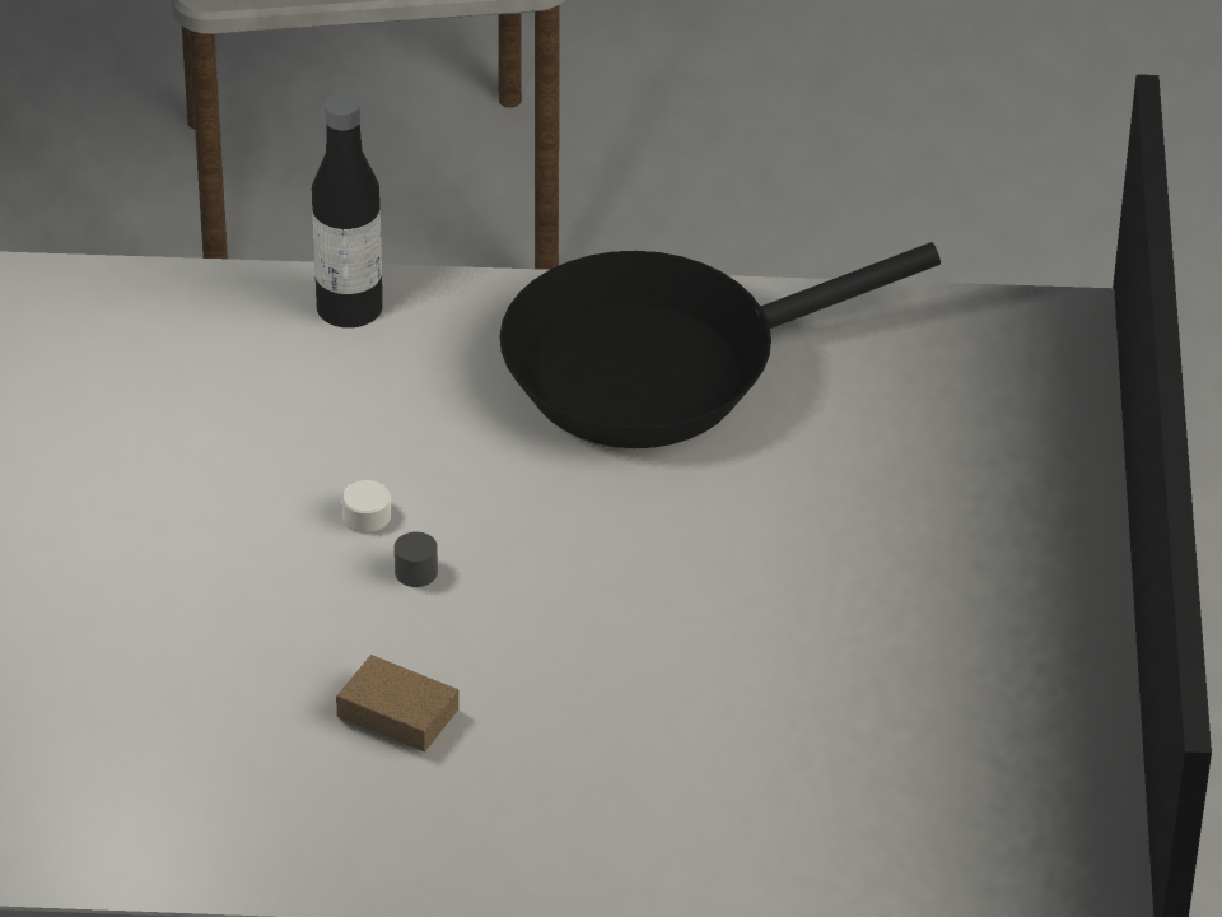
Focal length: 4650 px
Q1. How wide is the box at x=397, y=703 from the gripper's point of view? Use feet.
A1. 0.2ft.

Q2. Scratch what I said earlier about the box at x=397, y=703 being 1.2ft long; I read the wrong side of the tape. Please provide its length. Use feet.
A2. 0.3ft.

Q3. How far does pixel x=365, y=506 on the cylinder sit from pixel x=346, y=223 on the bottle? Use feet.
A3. 0.9ft.

